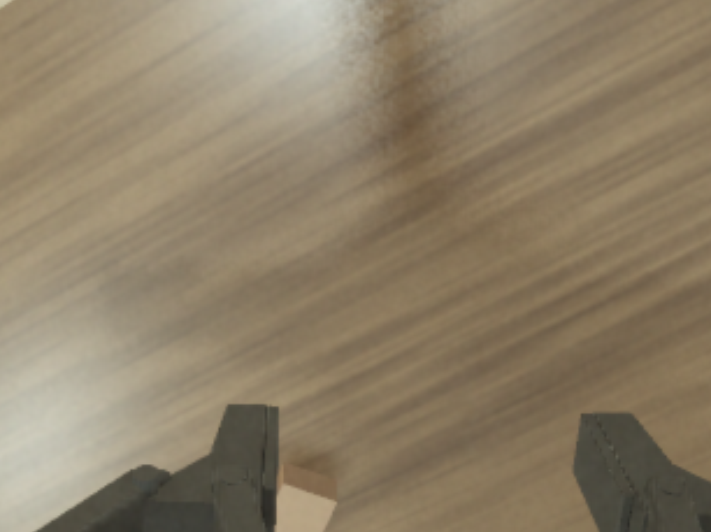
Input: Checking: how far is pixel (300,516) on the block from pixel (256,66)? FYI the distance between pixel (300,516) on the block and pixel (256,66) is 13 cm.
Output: 13 cm
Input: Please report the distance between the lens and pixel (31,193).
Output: 23.5 cm
